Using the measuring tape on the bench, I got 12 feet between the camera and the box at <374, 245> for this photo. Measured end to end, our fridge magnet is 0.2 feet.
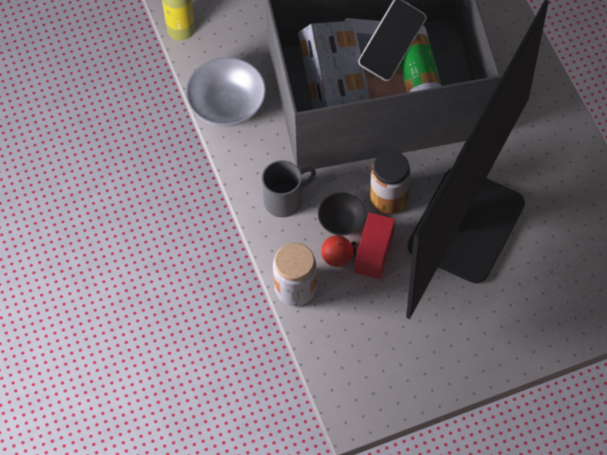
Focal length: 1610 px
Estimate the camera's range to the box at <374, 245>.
12 feet

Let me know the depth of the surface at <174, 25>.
13 feet

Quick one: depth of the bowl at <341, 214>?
12.4 feet

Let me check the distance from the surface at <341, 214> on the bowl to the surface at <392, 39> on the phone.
1.4 feet

